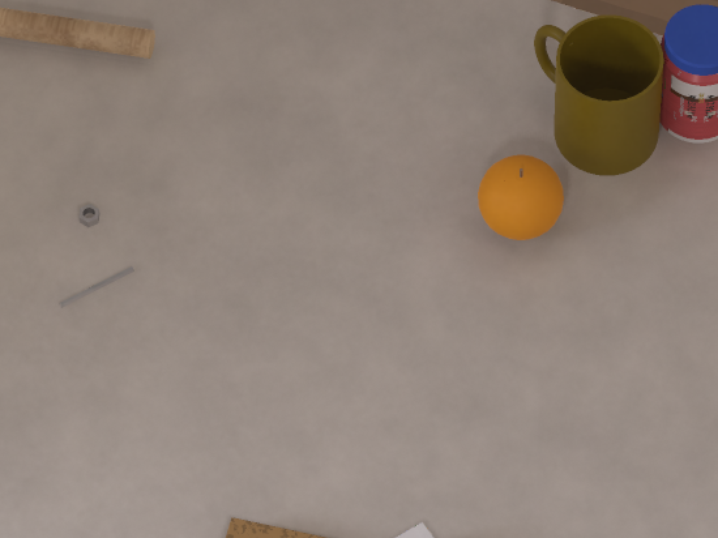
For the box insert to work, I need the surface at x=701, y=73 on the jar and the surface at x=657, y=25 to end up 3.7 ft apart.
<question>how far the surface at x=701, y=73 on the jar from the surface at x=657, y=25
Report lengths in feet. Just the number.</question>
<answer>4.1</answer>
